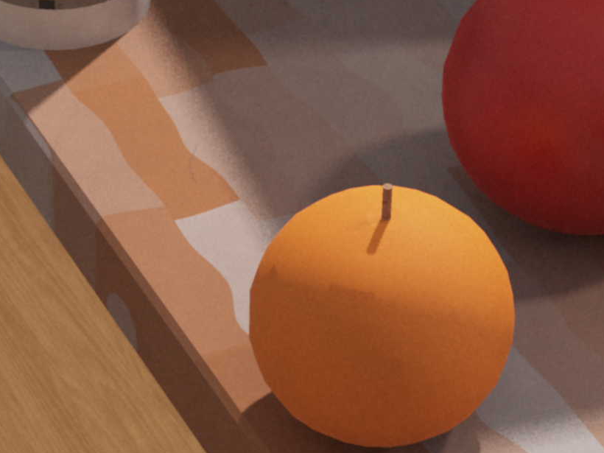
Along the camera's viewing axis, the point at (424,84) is 101.3 centimeters out.
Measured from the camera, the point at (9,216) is 235.3 centimeters away.
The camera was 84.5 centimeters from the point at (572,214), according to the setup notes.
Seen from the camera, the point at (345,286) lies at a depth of 76.7 centimeters.
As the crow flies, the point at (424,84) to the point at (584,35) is 10.4 centimeters.
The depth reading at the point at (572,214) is 84.5 centimeters.
